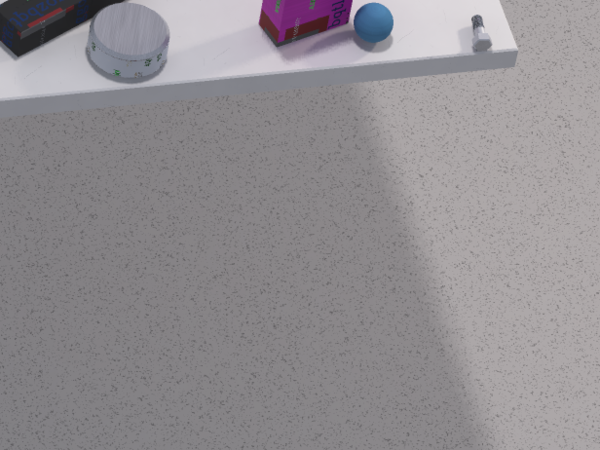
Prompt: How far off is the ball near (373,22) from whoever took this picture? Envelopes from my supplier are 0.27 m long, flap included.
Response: 5.56 m

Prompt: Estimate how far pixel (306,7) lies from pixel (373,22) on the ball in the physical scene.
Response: 0.08 m

